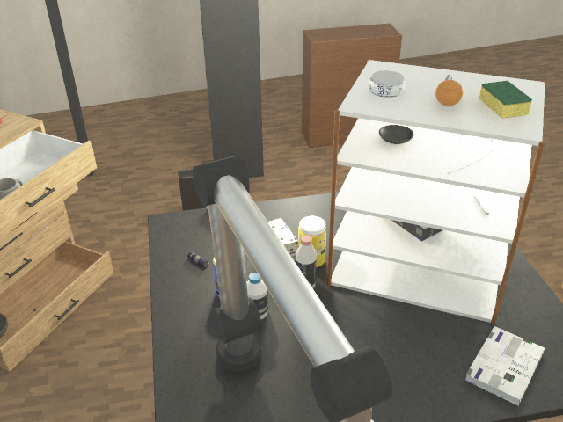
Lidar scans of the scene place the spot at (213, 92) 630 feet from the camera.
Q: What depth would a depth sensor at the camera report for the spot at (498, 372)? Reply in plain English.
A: That's 4.8 feet.
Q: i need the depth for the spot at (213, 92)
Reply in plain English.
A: That 630 feet doesn't fit this picture. I'd estimate 10.6 feet.
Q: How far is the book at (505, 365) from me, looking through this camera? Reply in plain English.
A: About 4.8 feet.
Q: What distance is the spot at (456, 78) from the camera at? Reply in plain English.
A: Around 5.1 feet.
